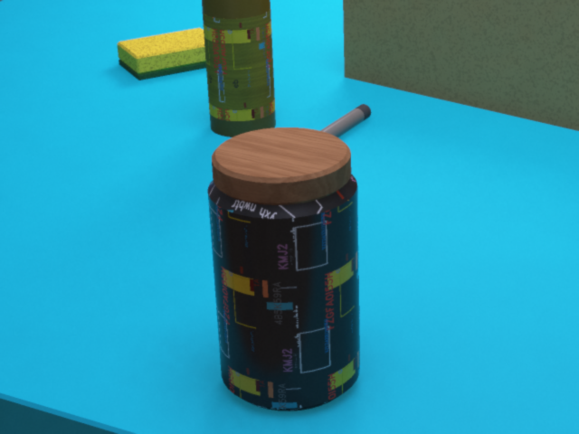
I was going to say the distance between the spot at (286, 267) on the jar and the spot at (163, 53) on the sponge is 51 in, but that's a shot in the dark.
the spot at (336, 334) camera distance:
25 in
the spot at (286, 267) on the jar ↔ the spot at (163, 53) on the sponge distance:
24 in
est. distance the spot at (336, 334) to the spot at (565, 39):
18 in
